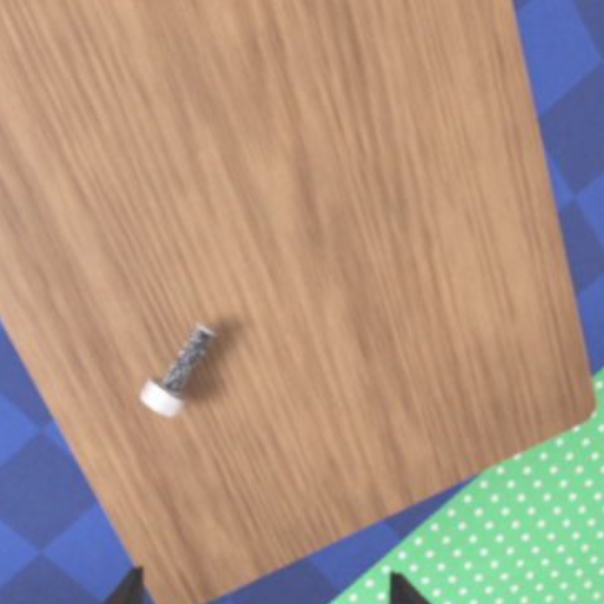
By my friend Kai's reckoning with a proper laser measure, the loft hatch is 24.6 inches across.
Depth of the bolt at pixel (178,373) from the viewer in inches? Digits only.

10.3

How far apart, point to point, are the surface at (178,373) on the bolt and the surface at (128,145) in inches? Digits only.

4.6

